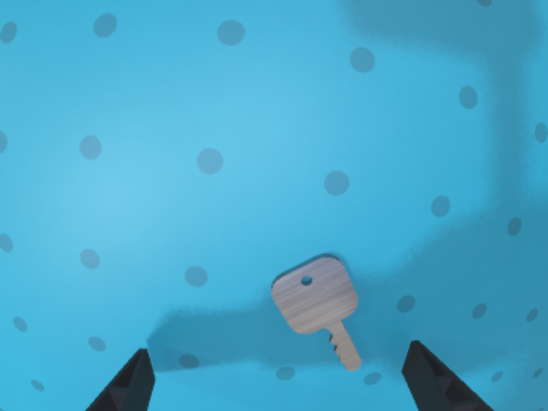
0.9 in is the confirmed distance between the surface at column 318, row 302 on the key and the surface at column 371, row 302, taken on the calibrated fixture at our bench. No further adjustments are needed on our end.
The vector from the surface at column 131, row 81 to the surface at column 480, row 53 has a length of 4.8 in.
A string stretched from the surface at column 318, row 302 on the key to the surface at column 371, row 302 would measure 0.9 in.
